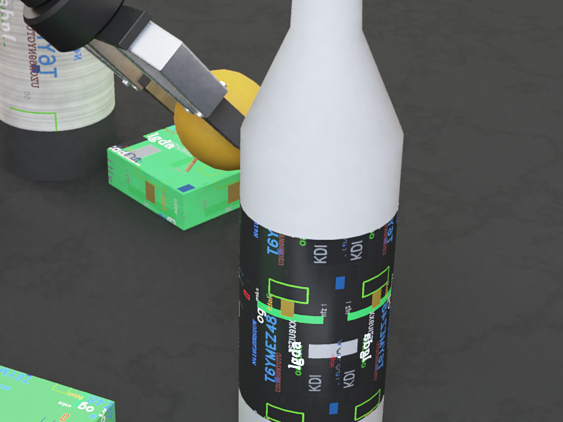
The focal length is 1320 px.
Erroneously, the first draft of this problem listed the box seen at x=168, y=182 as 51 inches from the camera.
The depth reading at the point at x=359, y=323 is 25 inches.
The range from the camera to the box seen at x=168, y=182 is 35 inches.
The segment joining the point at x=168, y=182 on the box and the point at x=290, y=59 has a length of 13 inches.
